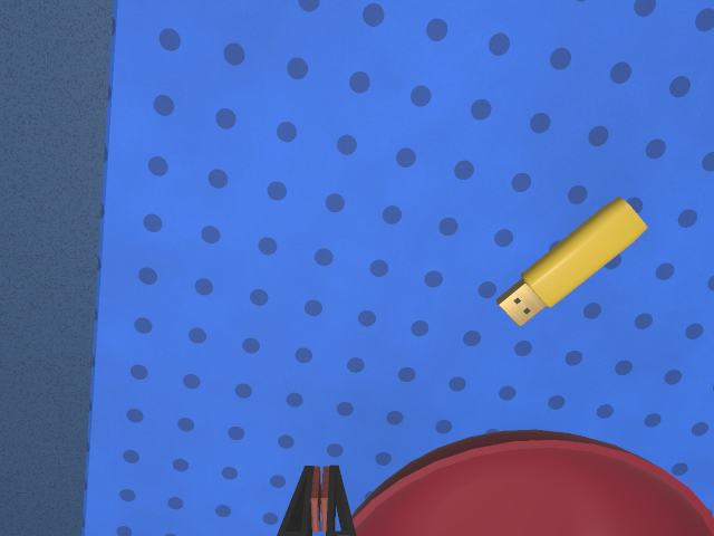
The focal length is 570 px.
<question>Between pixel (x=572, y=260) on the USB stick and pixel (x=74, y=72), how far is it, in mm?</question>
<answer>Approx. 1043 mm</answer>
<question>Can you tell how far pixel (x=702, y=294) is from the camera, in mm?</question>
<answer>Approx. 203 mm</answer>
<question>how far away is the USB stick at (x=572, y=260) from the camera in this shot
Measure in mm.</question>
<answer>Approx. 188 mm</answer>
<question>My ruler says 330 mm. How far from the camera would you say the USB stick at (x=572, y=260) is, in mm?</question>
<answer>330 mm</answer>
